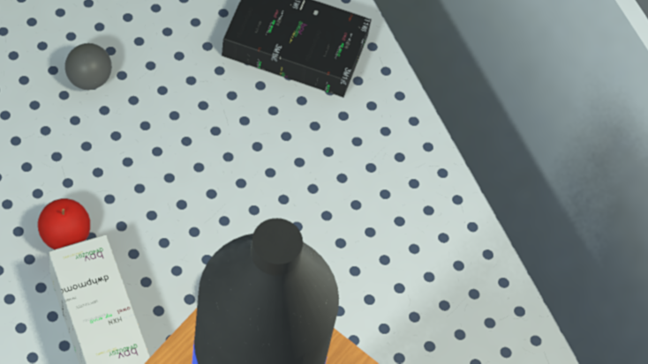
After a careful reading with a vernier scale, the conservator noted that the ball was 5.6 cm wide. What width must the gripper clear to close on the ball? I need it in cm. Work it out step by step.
Physical size = 5.6 cm (as stated)
No estimate is needed, so the answer is 5.6 cm.
